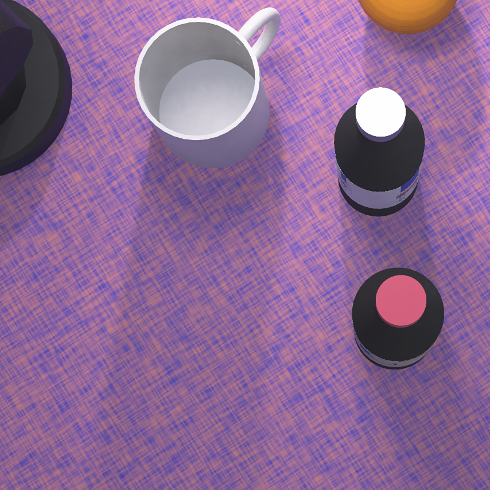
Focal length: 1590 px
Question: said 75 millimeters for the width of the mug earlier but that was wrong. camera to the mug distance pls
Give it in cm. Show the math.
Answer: Physical size: about 8.9 cm
Edges: (135, 75), (265, 90)
Size in the image = sqrt((265 - 135)^2 + (90 - 75)^2) = 131 px
Distance from the camera = focal length * physical size / size in the image = 1590 * 8.9 / 131 = 108.0 cm
